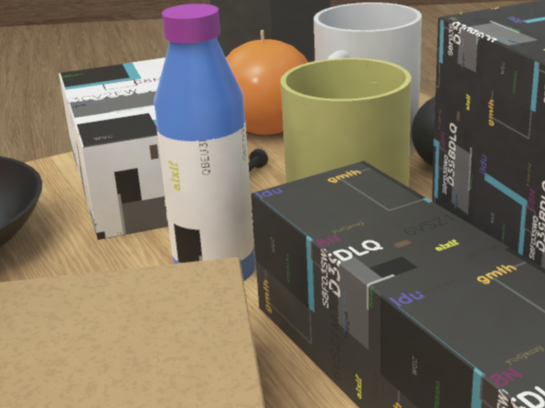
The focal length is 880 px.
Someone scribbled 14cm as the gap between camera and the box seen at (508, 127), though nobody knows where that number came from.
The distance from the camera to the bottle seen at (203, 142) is 47cm.
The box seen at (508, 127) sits 39cm from the camera.
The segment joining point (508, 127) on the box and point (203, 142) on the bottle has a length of 17cm.
